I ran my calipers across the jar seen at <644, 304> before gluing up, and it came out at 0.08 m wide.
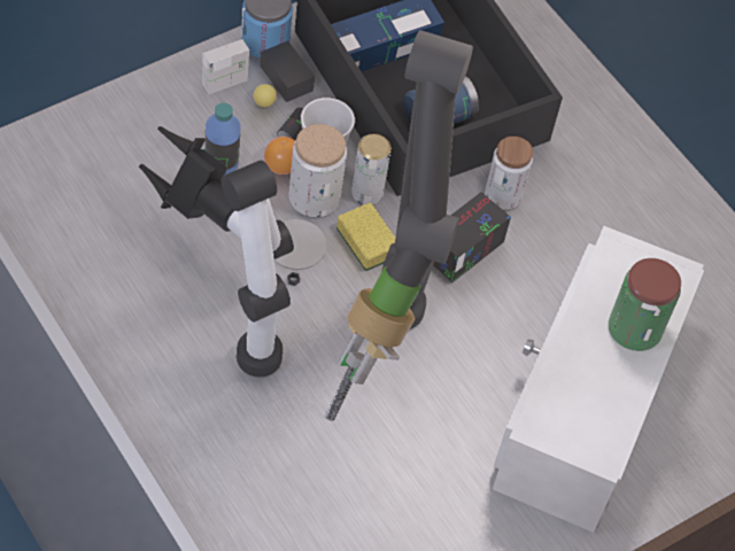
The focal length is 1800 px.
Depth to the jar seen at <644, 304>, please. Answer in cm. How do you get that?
Real size: about 8.0 cm (as stated)
Opposite edges: (619, 292), (671, 315)
Size in pixels = sqrt((671 - 619)^2 + (315 - 292)^2) = 57 px
Depth = focal length * real size / size in pixels = 1800 * 8.0 / 57 = 252.6 cm
